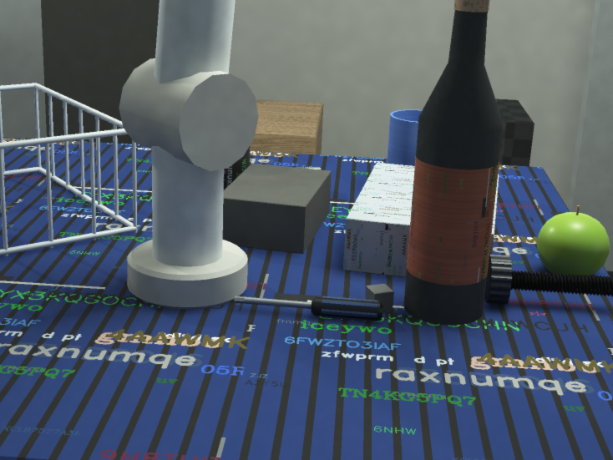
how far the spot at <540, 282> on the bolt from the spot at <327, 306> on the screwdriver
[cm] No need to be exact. Roughly 21 cm
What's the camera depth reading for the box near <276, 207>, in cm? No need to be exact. Roughly 107 cm
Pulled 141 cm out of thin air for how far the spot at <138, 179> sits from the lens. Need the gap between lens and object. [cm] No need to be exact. Roughly 132 cm
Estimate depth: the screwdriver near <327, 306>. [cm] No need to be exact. Roughly 92 cm
